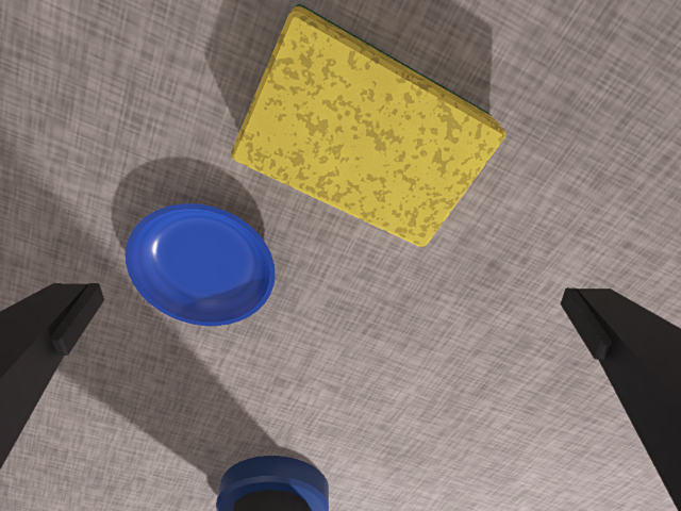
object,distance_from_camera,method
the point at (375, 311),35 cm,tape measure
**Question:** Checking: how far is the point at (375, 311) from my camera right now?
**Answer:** 35 cm.

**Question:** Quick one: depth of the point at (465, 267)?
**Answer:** 33 cm.

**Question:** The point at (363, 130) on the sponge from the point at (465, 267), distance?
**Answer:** 14 cm.

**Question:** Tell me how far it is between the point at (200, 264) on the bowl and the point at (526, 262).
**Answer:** 22 cm.

